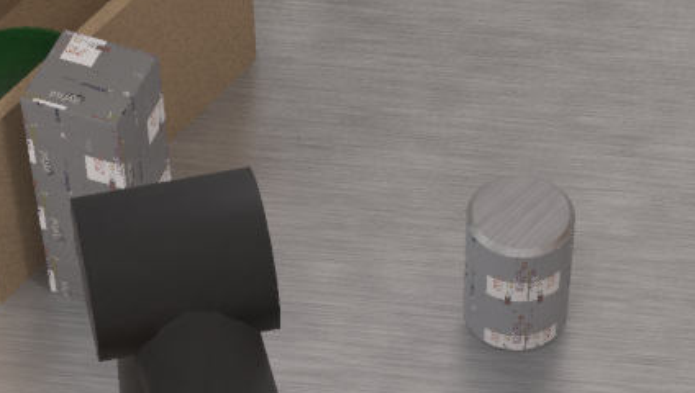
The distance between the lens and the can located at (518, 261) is 1.8 m.
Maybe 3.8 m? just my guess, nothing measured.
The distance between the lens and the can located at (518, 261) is 1.8 m.
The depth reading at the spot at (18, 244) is 1.9 m.
